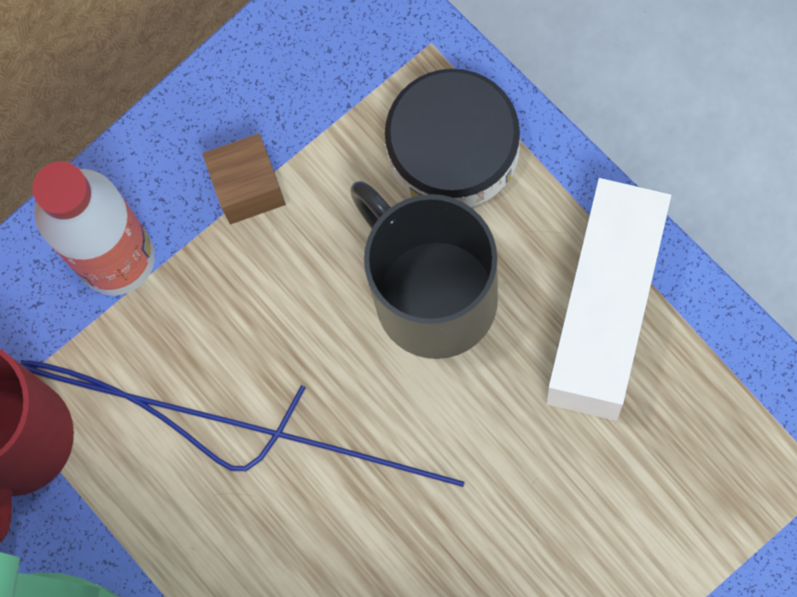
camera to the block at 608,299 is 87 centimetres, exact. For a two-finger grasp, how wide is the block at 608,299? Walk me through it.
Depth ~ 87.0 cm (your figure)
Edge pixels: (572, 291), (644, 308)
Apparent size = sqrt((644 - 572)**2 + (308 - 291)**2) = 74 px
Focal length ~ 1880 px
Actual size = depth * apparent size / focal length = 87.0 * 74 / 1880 = 3.4 cm
